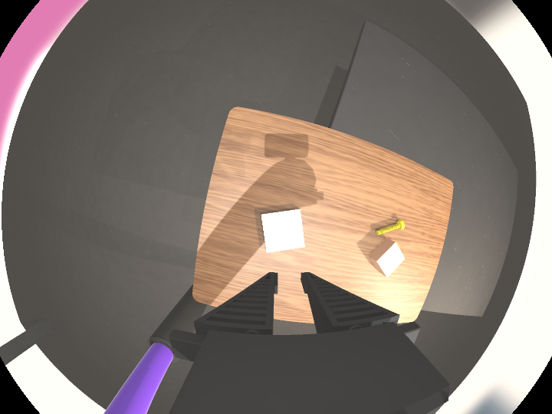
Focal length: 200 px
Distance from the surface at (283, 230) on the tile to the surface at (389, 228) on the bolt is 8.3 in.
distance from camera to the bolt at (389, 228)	13.4 in
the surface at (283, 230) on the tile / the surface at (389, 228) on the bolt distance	8.3 in
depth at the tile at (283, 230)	13.1 in
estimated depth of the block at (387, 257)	12.7 in
